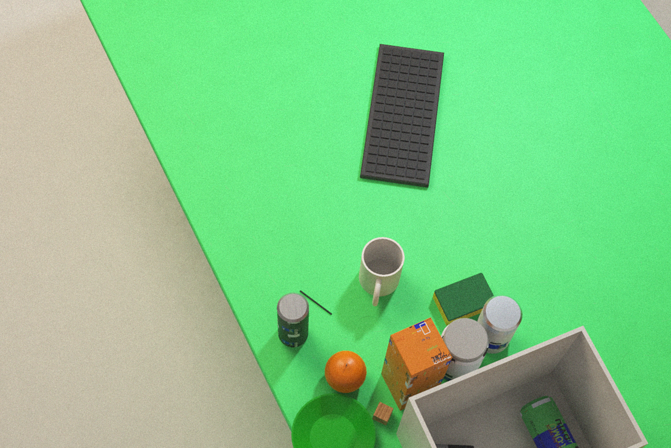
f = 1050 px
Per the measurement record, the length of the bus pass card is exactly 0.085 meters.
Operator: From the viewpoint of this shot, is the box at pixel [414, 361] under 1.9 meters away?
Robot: Yes
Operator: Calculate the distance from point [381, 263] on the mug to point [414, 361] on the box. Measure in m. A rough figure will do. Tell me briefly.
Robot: That's roughly 0.3 meters.
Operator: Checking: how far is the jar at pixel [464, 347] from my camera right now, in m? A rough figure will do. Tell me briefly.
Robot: Roughly 1.7 meters from the viewpoint.
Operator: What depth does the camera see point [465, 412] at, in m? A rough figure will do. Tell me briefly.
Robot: Depth: 1.8 meters.
